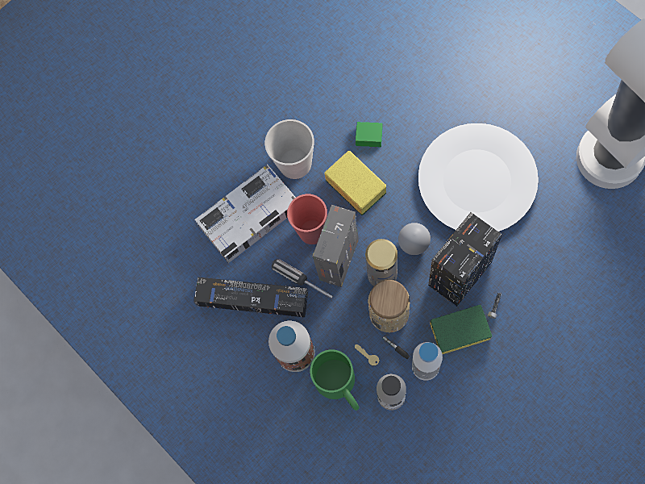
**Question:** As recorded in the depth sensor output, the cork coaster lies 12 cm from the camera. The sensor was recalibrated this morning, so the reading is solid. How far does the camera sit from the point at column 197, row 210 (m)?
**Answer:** 1.7

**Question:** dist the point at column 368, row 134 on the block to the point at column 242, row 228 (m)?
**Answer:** 0.29

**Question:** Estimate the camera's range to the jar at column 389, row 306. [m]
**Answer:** 1.51

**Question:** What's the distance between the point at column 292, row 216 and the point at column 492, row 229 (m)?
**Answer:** 0.35

